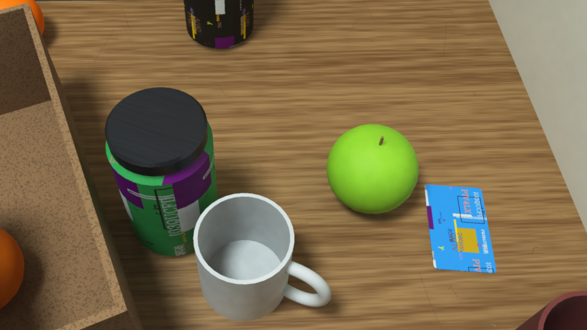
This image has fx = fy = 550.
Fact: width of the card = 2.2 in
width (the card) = 2.2 in
